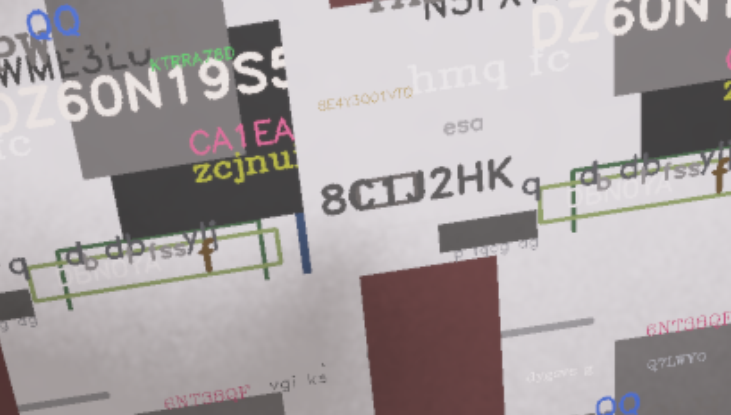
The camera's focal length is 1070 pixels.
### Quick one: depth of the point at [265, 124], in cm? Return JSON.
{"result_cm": 20.3}

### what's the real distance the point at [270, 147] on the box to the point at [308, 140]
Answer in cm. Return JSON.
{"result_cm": 0.7}

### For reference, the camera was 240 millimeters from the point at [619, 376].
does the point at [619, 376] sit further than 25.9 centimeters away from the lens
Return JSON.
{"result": false}

